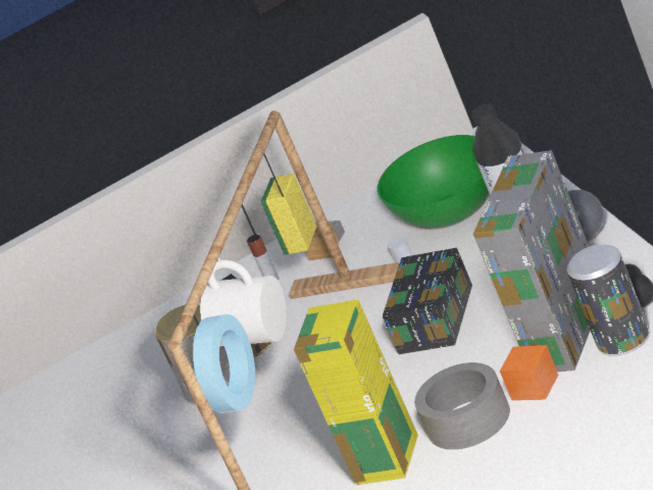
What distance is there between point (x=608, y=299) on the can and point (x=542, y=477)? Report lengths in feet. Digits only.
0.8
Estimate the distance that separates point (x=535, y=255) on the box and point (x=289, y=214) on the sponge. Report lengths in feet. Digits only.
1.3
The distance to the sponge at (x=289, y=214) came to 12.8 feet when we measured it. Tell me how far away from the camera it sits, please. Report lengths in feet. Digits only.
12.8
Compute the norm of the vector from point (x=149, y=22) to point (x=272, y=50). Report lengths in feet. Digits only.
1.6
